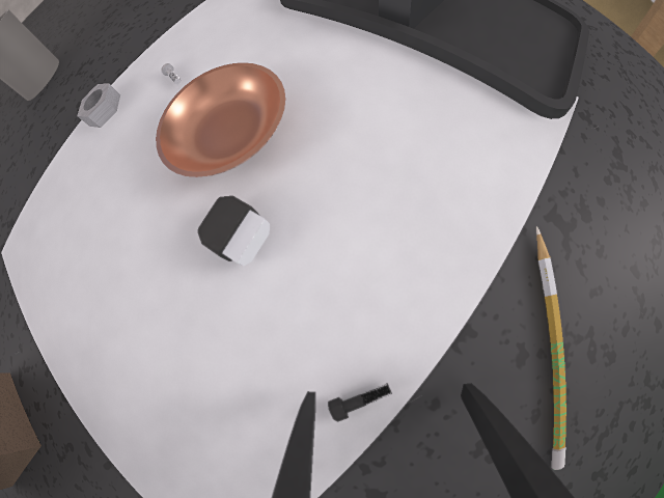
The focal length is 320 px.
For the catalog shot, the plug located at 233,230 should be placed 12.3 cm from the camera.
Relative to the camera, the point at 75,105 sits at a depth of 21.1 cm.
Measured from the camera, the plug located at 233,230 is 13.8 cm away.
